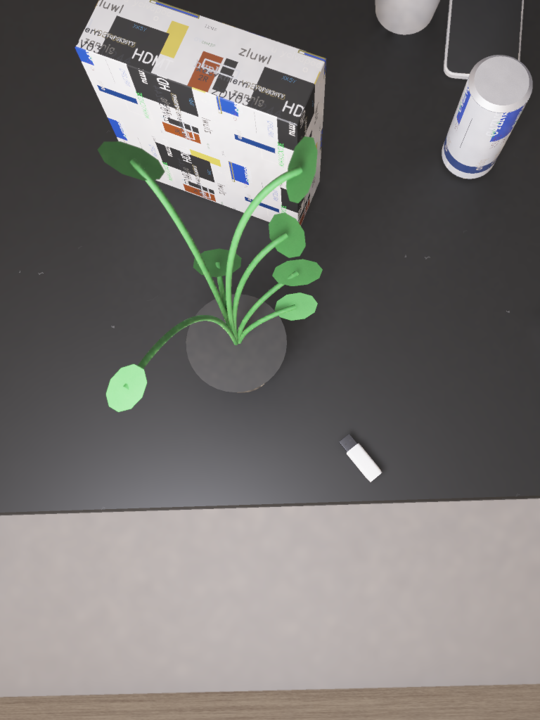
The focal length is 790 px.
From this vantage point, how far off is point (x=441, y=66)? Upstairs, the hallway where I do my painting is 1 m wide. approximately 0.803 m
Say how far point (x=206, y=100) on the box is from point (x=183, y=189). approximately 0.203 m
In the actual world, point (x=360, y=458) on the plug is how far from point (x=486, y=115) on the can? approximately 0.314 m
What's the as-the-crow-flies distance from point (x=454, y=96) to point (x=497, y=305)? approximately 0.221 m
